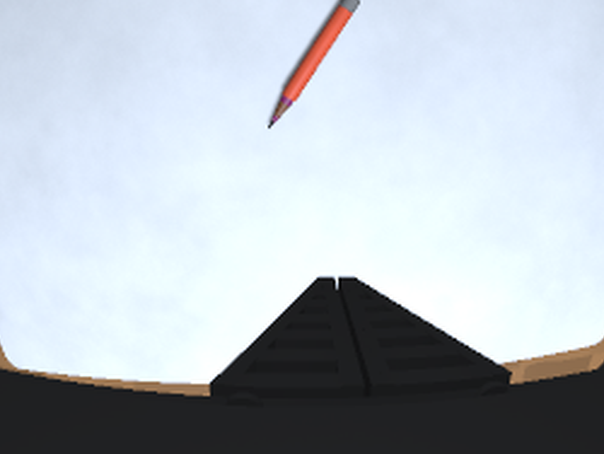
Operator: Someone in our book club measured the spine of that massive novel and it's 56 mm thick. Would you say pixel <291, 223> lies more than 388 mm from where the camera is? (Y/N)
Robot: N
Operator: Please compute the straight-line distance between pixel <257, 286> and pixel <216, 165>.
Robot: 88 mm
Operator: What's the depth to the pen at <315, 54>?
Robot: 245 mm
